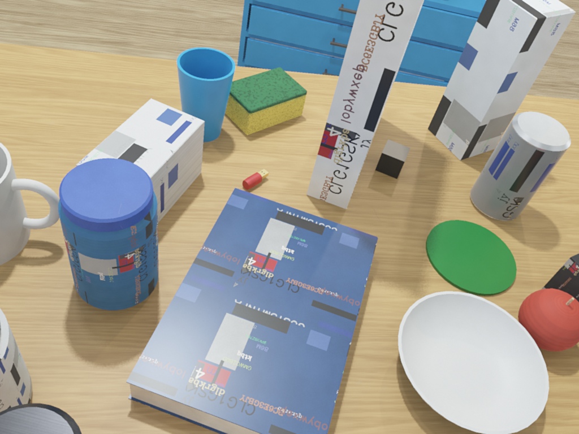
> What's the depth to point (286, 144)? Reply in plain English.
Roughly 69.3 cm.
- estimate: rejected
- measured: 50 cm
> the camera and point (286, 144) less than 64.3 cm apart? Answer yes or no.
Yes
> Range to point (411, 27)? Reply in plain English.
That's 33.4 cm.
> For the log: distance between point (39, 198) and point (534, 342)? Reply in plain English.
It comes to 37.4 cm.
